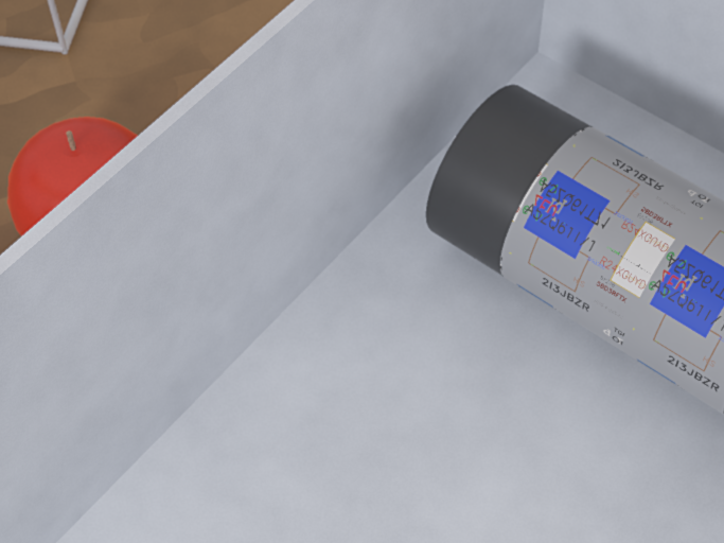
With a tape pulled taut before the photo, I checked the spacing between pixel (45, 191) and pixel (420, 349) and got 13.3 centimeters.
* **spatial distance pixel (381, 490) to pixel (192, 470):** 6 centimeters
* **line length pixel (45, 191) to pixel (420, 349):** 13.3 centimeters
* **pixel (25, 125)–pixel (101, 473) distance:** 15.9 centimeters
